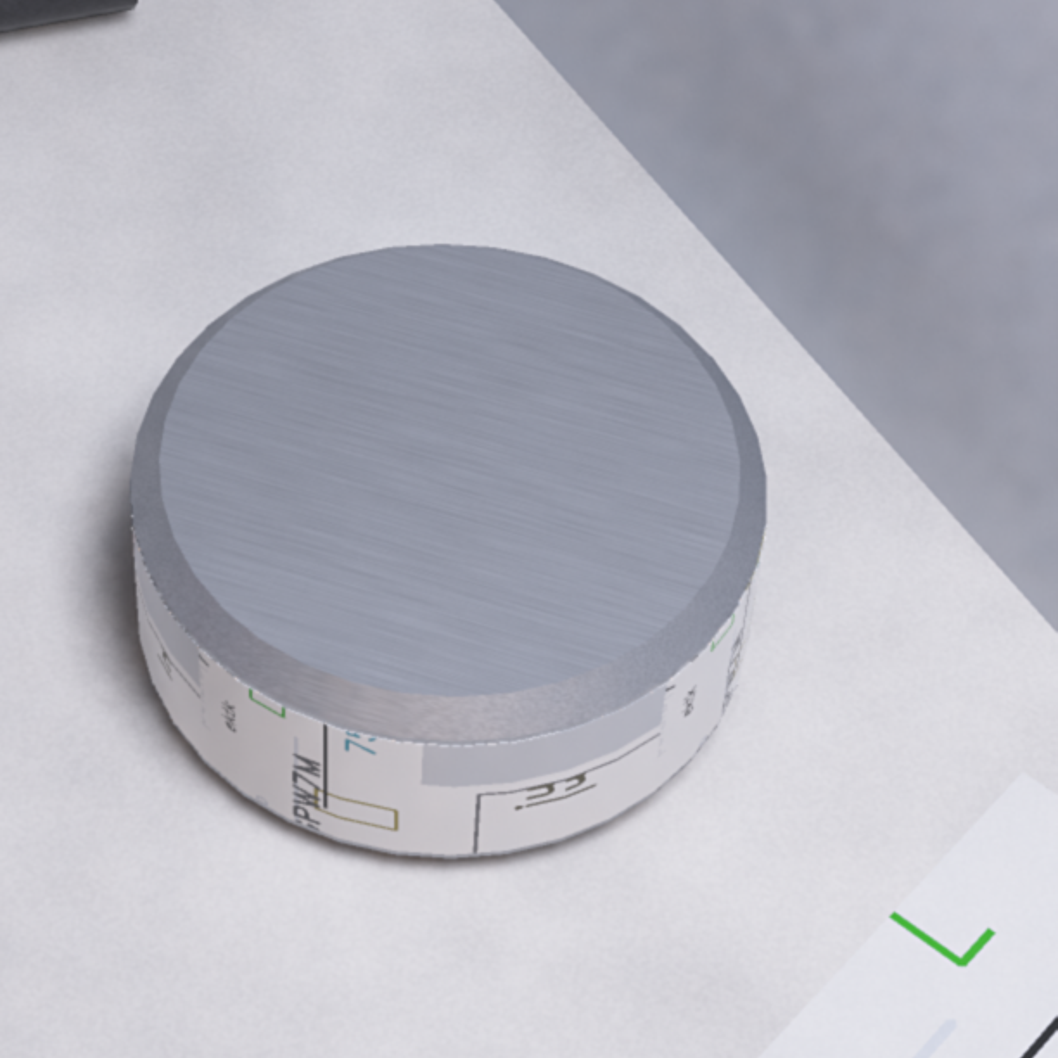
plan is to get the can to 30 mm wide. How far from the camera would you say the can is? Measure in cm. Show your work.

Physical size ≈ 8.2 cm
Opposite edges: (135, 551), (761, 551)
Size in the image = 761 - 135 = 626 px
Focal length ≈ 3540 px
Distance = focal length * physical size / size in the image = 3540 * 8.2 / 626 = 46.4 cm
